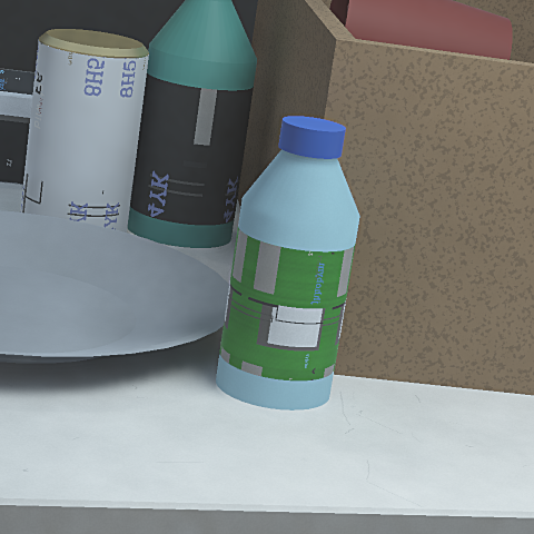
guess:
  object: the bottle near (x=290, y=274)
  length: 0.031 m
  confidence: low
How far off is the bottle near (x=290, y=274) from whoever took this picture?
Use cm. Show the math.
Physical size ~ 13.9 cm
Edges: (268, 408), (315, 118)
Apparent size = sqrt((315 - 268)**2 + (408 - 118)**2) = 294 px
Focal length ~ 1600 px
Depth = focal length * physical size / apparent size = 1600 * 13.9 / 294 = 75.6 cm
